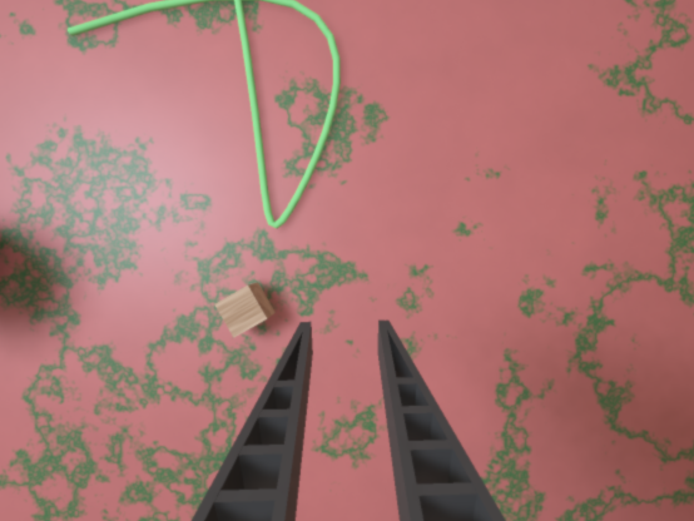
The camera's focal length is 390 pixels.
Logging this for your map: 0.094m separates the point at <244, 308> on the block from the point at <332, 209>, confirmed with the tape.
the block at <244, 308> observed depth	0.268m
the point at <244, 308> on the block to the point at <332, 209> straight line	0.094m
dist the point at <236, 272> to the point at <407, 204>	0.137m
